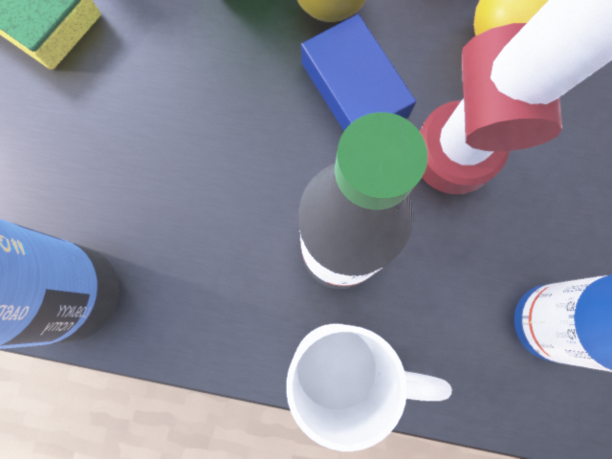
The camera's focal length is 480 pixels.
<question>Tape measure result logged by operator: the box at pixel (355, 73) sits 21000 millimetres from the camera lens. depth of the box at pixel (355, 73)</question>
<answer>It looks closer to 382 millimetres, so I'd double-check that 21000 millimetres.</answer>
